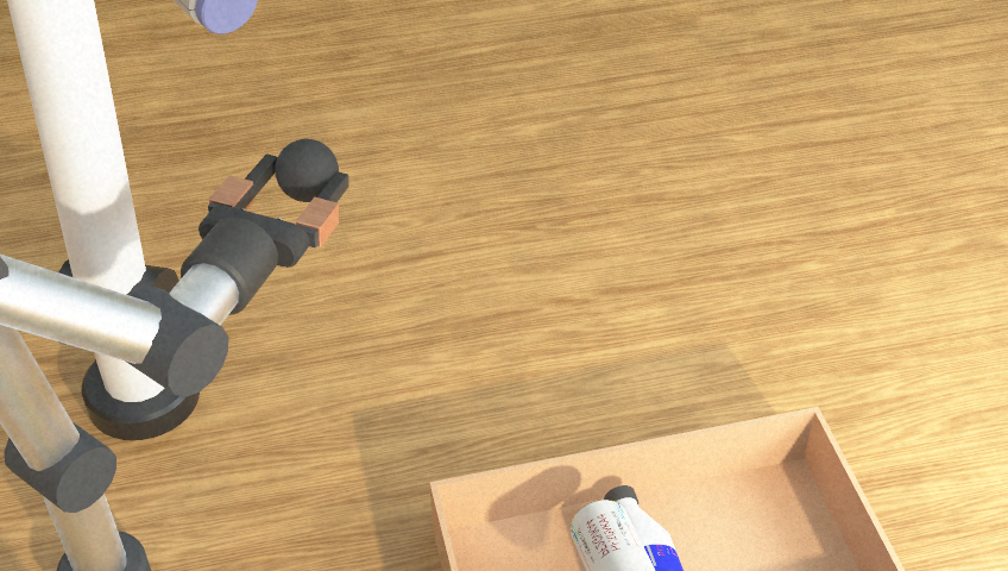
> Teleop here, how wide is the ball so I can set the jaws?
49 mm
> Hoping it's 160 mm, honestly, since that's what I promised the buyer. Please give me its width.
49 mm
